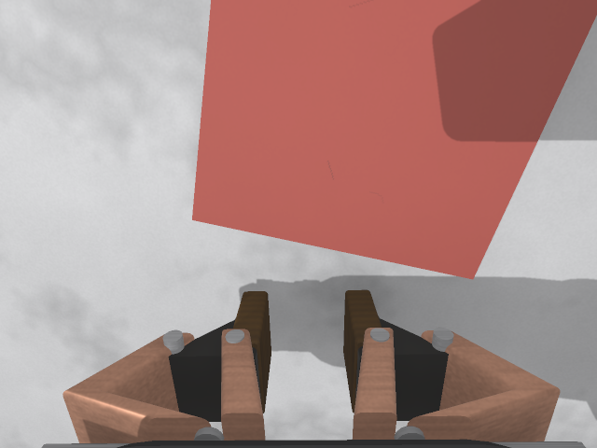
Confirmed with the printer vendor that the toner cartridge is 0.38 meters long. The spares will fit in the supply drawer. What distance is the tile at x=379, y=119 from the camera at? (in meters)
Approximately 0.088 meters.
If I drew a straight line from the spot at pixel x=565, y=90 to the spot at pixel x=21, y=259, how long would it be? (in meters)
Straight line: 0.164 meters.
